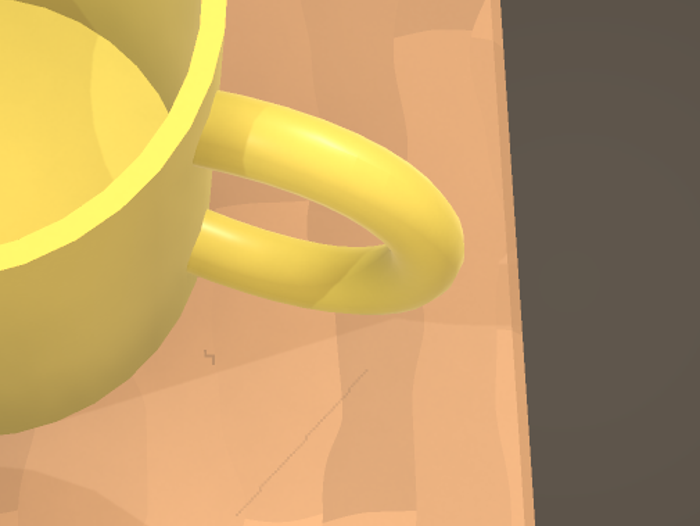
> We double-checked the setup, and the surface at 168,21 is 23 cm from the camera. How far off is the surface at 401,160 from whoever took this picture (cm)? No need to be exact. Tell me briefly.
Depth: 20 cm.
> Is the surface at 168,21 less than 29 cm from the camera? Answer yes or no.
Yes.
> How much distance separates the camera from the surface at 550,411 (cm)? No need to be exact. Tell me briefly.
78 cm.
